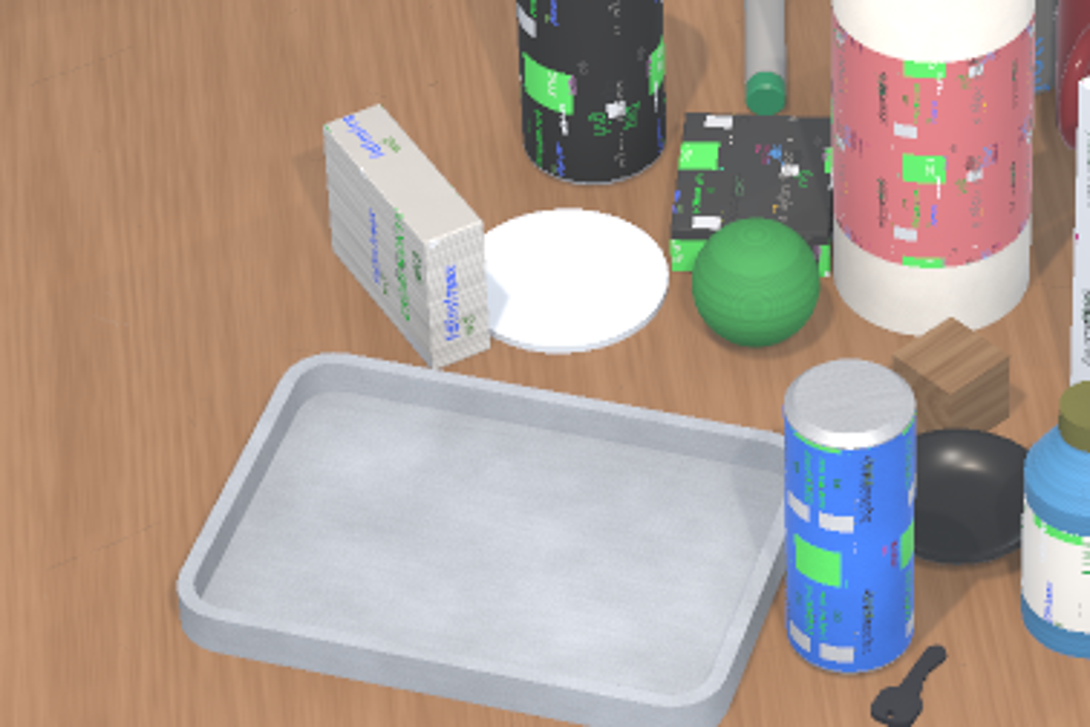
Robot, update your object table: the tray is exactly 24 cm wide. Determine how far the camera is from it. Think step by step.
Real span ≈ 24.0 cm (as stated)
Endpoints: (220, 494), (773, 596)
Apparent span = √((773 − 220)² + (596 − 494)²) = 562 px
Focal length ≈ 5780 px
Depth = focal length × real span / apparent span = 5780 × 24.0 / 562 = 246.8 cm
